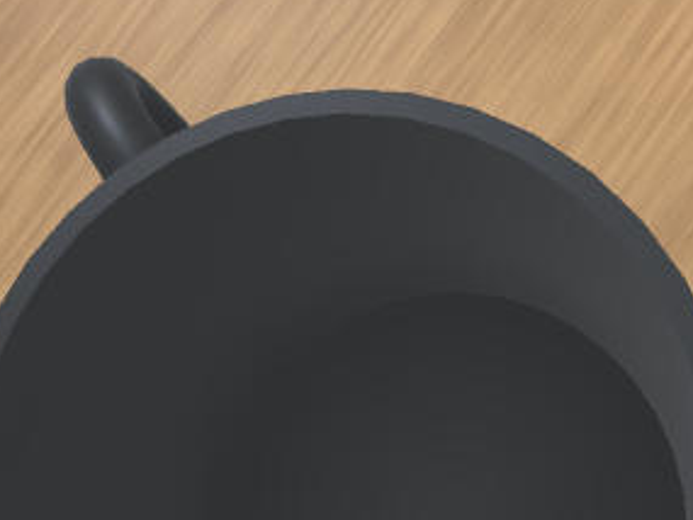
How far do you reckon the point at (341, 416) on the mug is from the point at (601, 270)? 0.077 metres.
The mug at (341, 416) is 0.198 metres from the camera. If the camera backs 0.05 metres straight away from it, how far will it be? 0.248 metres.
